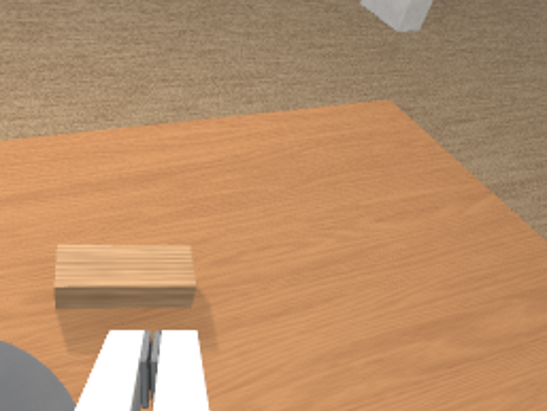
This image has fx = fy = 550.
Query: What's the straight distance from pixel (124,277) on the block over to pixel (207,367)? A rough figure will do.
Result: 3 inches.
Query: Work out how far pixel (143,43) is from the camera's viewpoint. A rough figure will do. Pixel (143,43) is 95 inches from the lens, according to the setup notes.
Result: 95 inches.
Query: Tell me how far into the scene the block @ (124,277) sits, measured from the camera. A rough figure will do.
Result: 14 inches.
